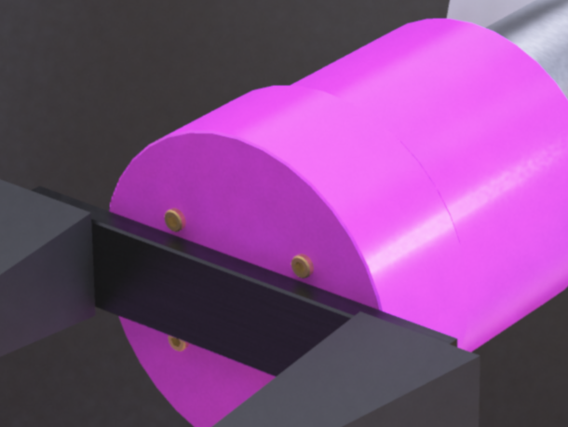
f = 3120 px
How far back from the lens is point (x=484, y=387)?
The camera depth at point (x=484, y=387) is 102.5 centimetres.
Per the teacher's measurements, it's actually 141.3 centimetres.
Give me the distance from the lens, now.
The camera depth at point (x=484, y=387) is 141.3 centimetres.
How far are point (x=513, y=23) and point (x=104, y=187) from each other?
The direct distance between point (x=513, y=23) and point (x=104, y=187) works out to 34 centimetres.
